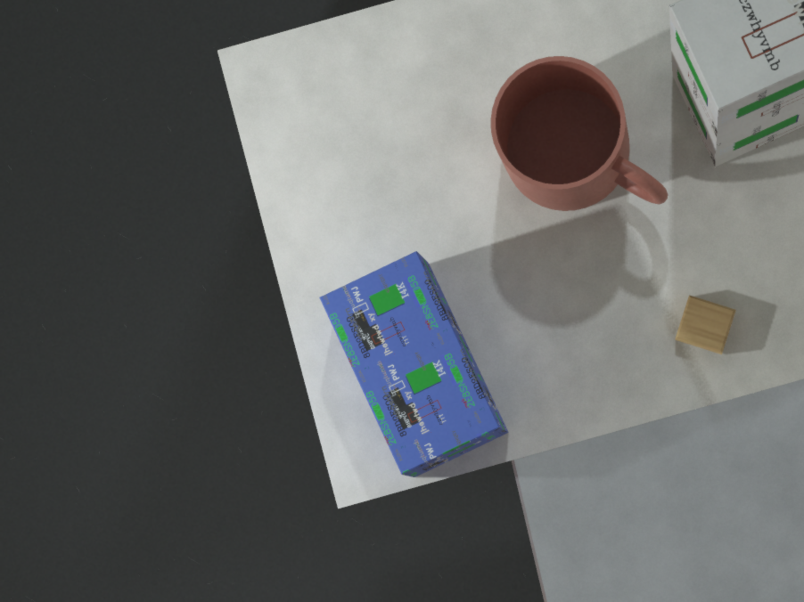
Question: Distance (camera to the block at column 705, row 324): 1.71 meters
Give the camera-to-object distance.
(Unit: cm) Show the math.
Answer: Distance from the camera ≈ 171.0 cm (given)
Answer: 171.0 cm
